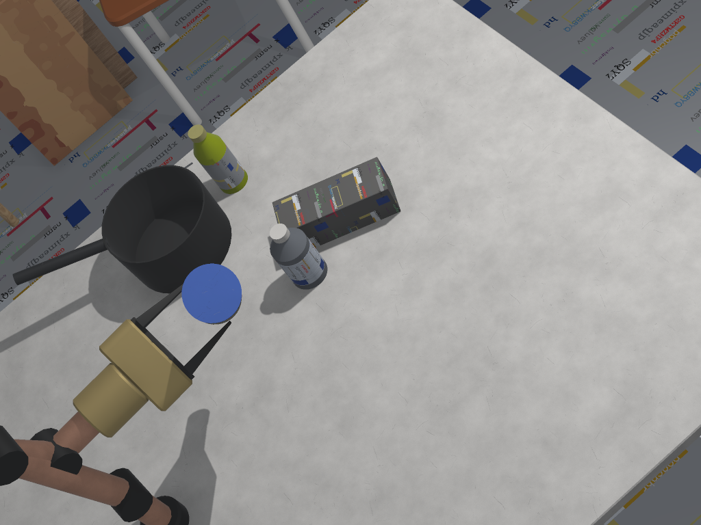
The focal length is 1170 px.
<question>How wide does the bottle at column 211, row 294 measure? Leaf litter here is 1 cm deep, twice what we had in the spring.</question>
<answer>My estimate is 7 cm.</answer>
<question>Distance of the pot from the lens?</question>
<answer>I'd estimate 216 cm.</answer>
